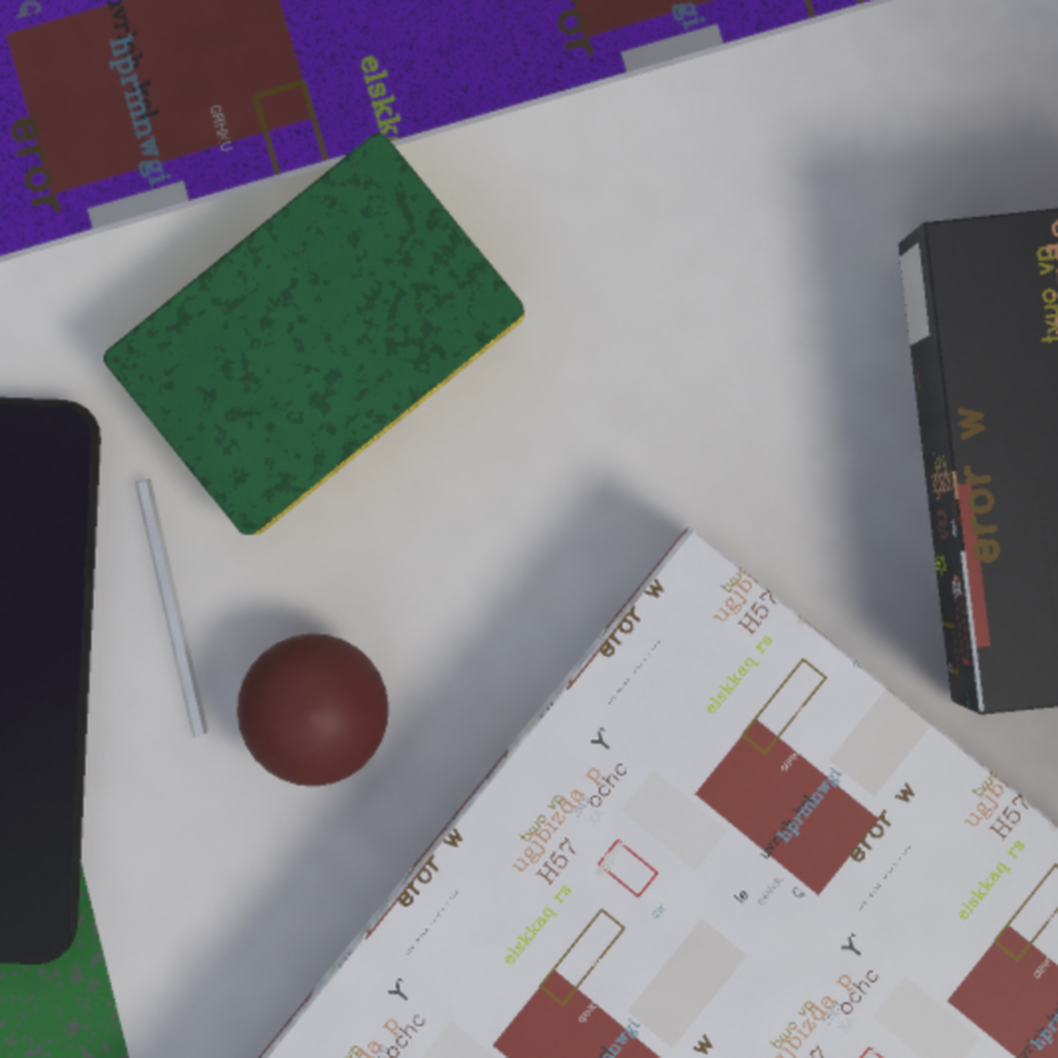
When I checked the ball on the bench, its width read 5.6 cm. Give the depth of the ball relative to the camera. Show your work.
Actual size = 5.6 cm (as stated)
Endpoints: (260, 762), (365, 657)
Size in pixels = √((365 - 260)² + (762 - 657)²) = 148 px
Focal length ≈ 3410 px
Depth = focal length × actual size / size in pixels = 3410 × 5.6 / 148 = 129.0 cm
